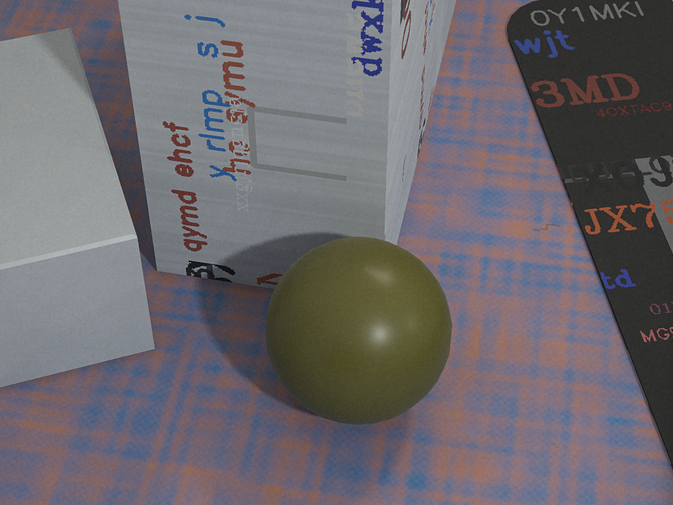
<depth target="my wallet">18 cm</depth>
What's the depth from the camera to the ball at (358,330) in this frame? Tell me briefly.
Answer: About 29 cm from the camera.
